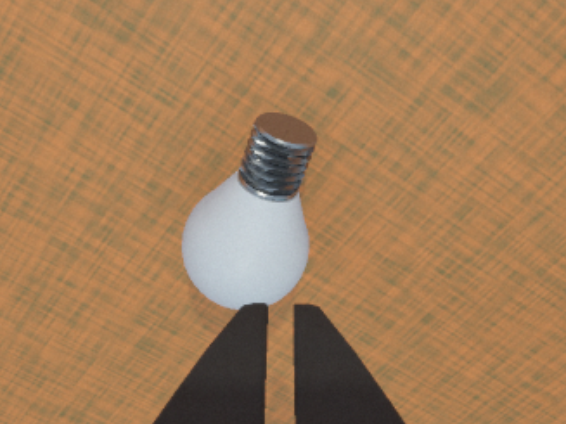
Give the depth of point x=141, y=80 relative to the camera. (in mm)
151
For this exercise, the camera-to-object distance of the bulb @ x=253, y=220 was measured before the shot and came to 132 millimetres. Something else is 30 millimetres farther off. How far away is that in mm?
162
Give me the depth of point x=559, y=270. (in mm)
166
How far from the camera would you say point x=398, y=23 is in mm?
132
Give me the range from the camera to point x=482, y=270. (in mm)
166
